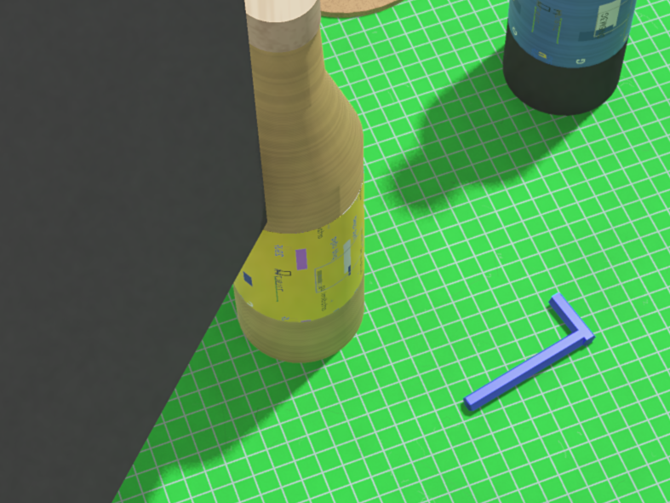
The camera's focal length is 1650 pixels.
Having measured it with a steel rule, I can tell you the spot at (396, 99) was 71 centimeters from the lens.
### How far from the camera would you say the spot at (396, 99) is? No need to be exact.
71 centimeters

